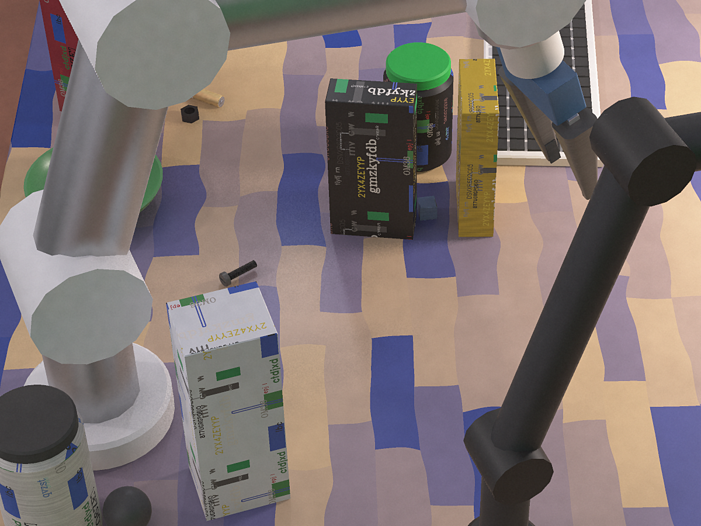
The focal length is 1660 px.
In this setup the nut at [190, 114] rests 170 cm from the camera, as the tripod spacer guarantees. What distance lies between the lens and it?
170 cm
